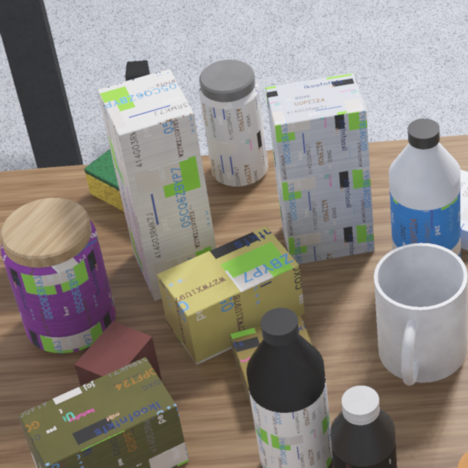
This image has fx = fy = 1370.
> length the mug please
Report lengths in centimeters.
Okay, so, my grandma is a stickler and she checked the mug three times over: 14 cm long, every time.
14 cm
